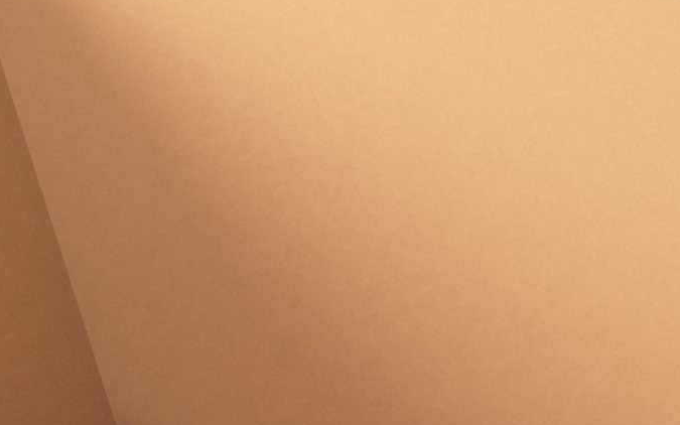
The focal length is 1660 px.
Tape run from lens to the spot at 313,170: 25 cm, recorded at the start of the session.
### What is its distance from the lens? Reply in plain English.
25 cm from the camera.

